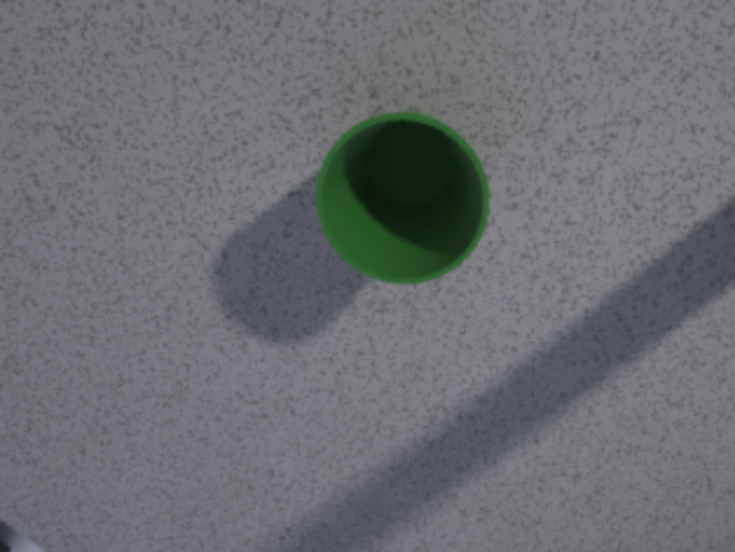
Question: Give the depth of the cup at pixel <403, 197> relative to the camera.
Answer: About 377 millimeters.

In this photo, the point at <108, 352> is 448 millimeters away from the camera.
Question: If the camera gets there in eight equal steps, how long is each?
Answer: 56 millimeters.

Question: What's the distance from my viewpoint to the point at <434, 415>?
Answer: About 439 millimeters.

